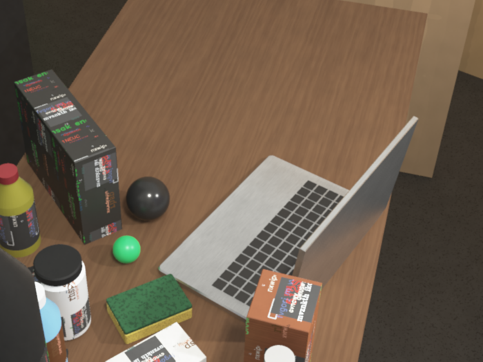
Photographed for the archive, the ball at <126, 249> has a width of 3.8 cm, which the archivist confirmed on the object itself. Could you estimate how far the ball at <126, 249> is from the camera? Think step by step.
Actual span ≈ 3.8 cm, as given
Edge pixels: (113, 249), (140, 249)
Apparent span = 140 - 113 = 27 px
Focal length ≈ 890 px
Depth = focal length × actual span / apparent span = 890 × 3.8 / 27 = 125.3 cm
